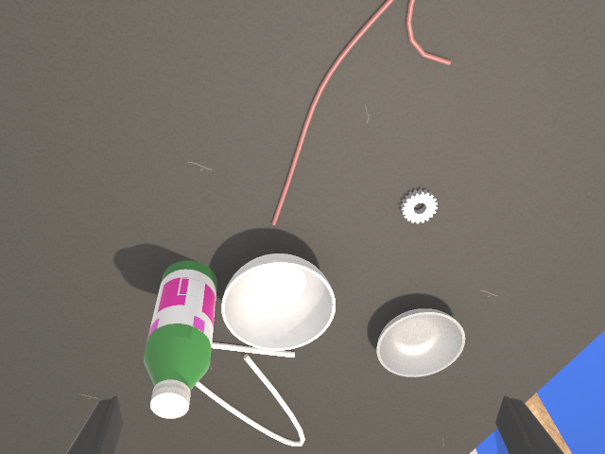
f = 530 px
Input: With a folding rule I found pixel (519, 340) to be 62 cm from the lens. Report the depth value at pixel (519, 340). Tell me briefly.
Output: Relative to the camera, pixel (519, 340) sits at a depth of 62 cm.
